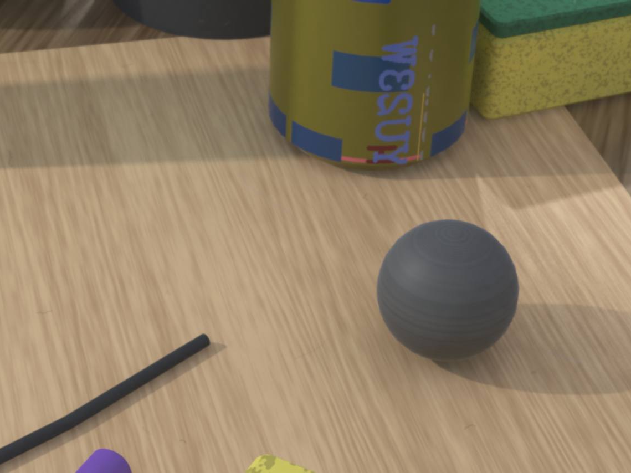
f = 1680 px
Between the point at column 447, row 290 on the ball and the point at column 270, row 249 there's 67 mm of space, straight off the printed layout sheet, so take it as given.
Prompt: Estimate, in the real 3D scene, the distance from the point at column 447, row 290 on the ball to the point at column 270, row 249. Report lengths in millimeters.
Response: 67

